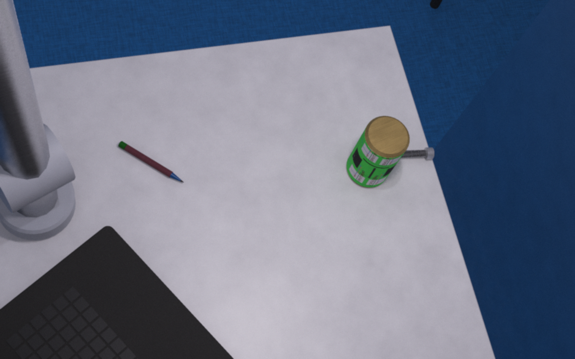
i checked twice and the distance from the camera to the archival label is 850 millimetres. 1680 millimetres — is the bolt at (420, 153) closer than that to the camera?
yes
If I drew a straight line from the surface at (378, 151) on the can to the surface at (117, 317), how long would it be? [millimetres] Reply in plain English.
It comes to 426 millimetres.
